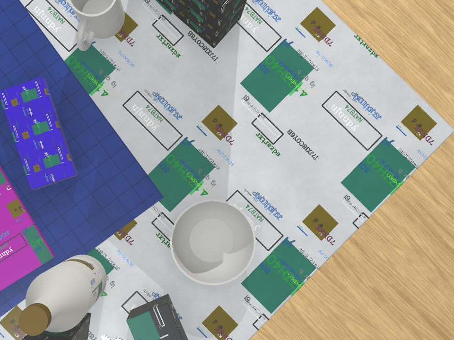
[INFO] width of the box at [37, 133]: 74 millimeters
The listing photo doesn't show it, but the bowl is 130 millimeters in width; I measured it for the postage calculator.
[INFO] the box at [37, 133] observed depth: 903 millimeters
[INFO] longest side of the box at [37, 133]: 165 millimeters
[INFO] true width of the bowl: 130 millimeters
